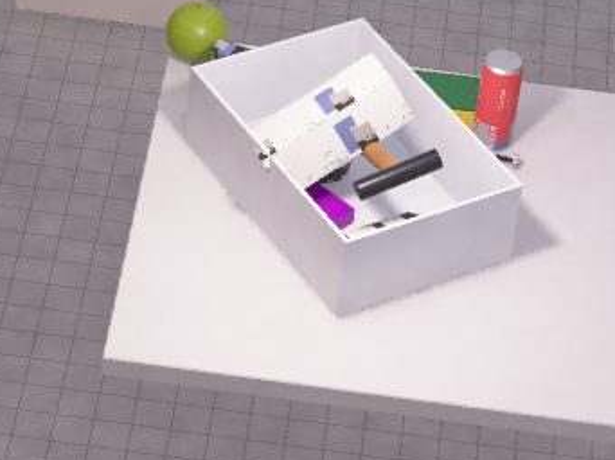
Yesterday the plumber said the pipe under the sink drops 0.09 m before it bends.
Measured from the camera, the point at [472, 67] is 5.59 m away.
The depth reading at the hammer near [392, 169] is 3.97 m.
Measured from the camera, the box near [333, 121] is 4.02 m away.
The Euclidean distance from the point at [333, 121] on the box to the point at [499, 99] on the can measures 0.28 m.
